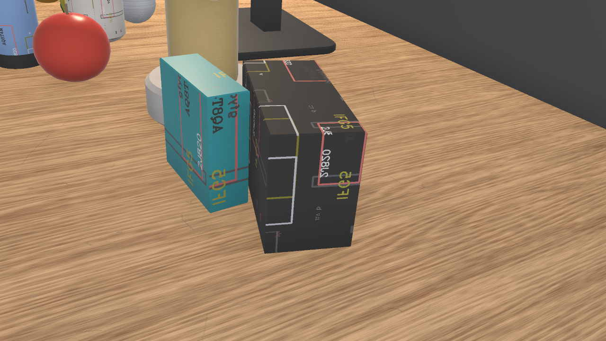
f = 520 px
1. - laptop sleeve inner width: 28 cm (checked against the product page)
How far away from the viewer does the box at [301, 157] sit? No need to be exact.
It's roughly 29 cm from the lens.
